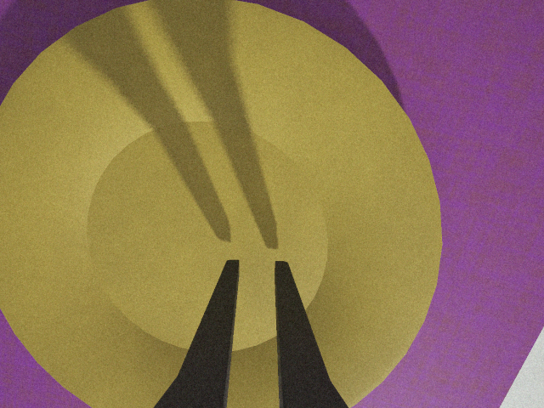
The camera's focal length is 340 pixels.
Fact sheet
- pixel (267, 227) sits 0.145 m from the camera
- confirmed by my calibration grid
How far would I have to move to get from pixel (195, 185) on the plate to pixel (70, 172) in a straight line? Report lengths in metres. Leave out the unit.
0.052
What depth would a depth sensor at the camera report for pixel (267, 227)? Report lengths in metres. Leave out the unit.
0.145
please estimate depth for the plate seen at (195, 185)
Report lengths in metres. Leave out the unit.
0.142
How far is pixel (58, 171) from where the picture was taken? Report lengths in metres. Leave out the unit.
0.136
